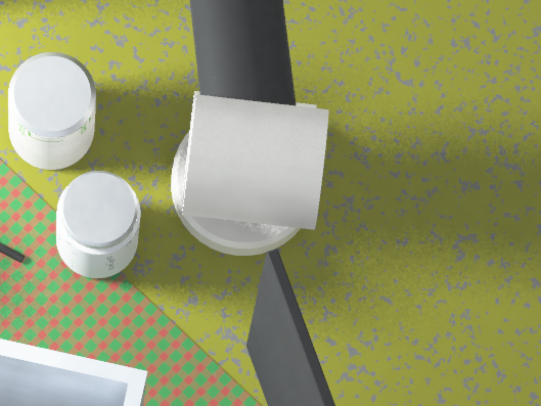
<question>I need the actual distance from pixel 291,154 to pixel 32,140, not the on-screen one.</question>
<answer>0.44 metres.</answer>
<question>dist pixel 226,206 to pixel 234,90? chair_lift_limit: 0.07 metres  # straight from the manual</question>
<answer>0.08 metres.</answer>
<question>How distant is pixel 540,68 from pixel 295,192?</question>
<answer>0.55 metres.</answer>
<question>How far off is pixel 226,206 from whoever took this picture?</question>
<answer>3.75 metres.</answer>
